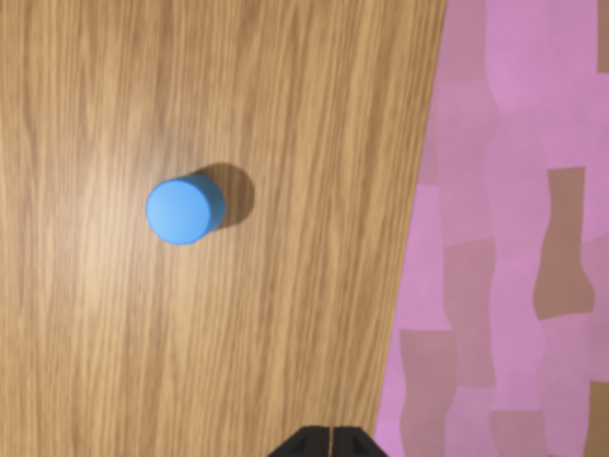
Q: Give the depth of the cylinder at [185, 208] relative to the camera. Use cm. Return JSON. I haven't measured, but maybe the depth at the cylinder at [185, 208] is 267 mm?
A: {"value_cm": 30.7}
